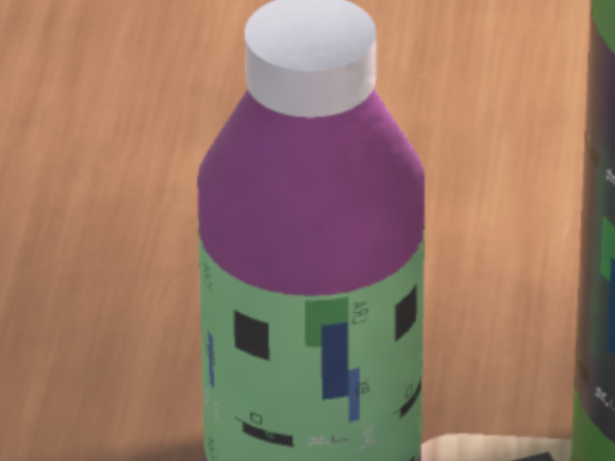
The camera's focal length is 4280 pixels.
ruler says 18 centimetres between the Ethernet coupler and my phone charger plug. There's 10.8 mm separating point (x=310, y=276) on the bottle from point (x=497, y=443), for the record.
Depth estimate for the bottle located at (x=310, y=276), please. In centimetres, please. 98.9 centimetres
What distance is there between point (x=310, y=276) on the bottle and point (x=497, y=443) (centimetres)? It looks closer to 10.8 centimetres, so I'd double-check that 10.8 mm.
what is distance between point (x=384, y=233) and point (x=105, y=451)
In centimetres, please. 12.4 centimetres
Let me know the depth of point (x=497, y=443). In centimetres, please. 107.7 centimetres
